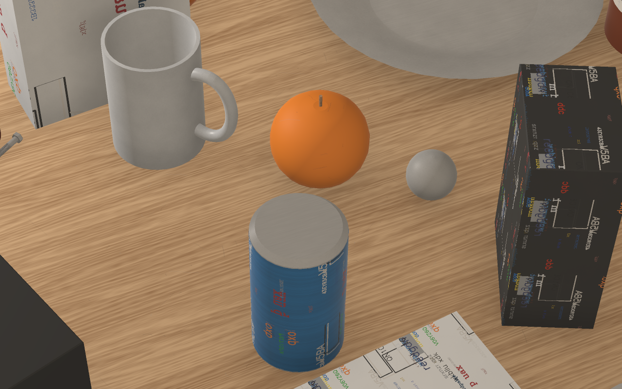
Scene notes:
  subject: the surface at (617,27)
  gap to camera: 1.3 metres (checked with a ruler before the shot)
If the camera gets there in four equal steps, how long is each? That comes to 0.325 metres.
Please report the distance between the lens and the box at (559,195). That's 0.988 metres.
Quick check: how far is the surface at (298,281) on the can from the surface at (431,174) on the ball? I get 0.216 metres.
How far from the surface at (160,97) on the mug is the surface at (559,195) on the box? I get 0.34 metres.
